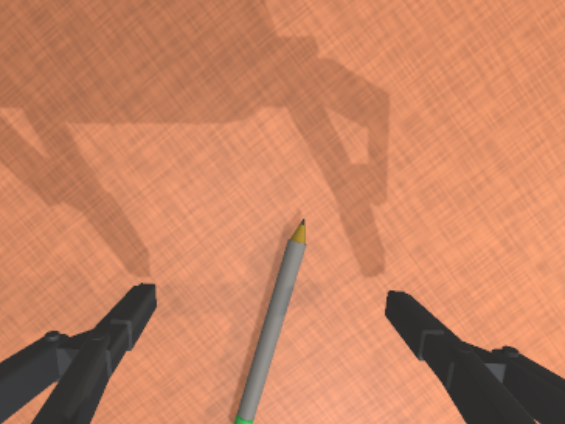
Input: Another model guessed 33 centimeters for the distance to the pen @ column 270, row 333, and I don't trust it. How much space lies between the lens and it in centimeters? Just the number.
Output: 18.2
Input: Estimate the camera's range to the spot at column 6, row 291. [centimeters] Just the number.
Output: 17.6
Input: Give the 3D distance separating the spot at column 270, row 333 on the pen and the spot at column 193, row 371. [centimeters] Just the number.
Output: 4.7
